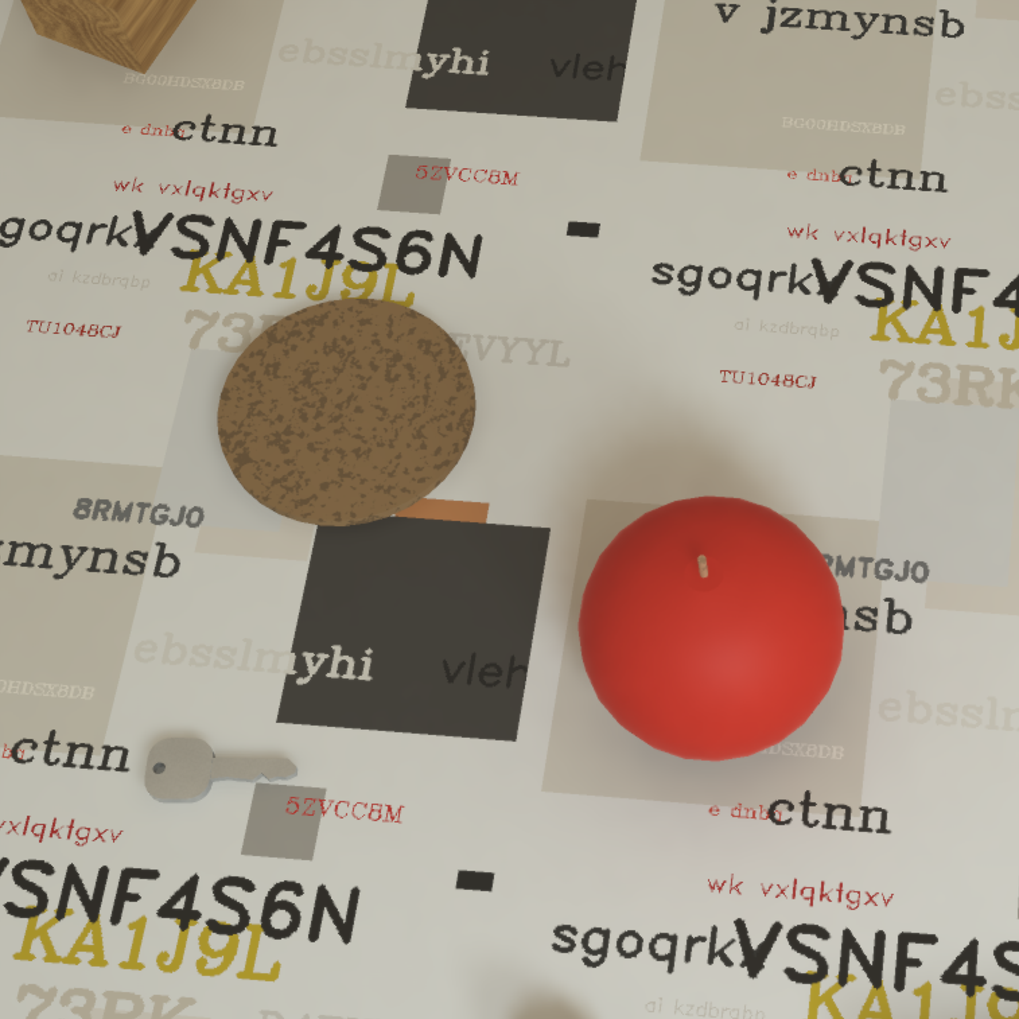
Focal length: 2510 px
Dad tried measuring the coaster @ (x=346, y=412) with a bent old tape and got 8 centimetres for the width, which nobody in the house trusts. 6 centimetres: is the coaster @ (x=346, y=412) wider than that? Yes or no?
yes
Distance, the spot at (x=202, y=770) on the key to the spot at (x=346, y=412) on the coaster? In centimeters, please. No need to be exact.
14
